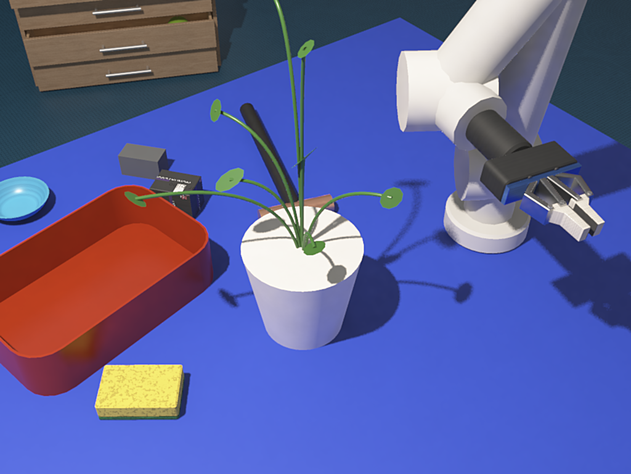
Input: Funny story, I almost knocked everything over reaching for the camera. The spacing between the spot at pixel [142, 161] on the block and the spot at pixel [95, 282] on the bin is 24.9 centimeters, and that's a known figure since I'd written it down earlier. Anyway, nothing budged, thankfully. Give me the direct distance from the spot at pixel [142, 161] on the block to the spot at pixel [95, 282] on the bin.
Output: 24.9 centimeters
